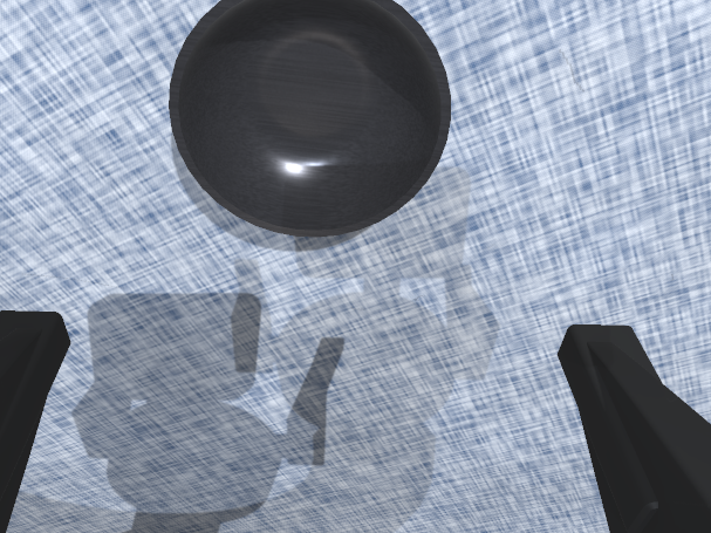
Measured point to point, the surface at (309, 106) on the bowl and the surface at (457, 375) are 16 cm apart.
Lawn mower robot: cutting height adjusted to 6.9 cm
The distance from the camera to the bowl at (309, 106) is 20.8 cm.
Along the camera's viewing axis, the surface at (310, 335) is 28.5 cm out.
